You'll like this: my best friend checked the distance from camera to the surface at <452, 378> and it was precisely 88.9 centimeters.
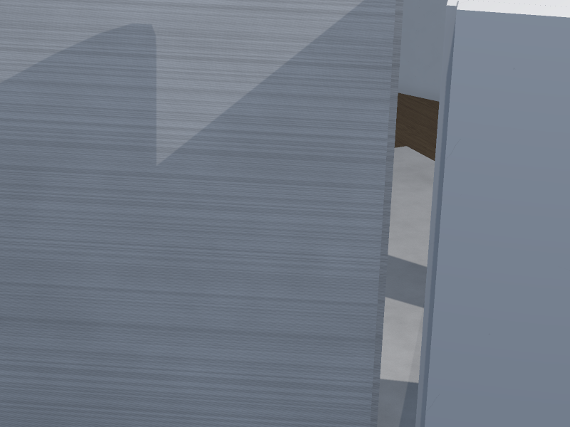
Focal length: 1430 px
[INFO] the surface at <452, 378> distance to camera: 88.9 centimeters
